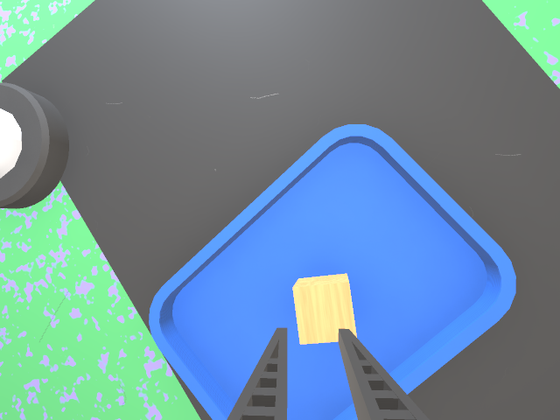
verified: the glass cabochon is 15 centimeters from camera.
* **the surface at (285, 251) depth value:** 21 centimeters
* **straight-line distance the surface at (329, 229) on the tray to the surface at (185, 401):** 15 centimeters
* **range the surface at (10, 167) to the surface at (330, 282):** 23 centimeters
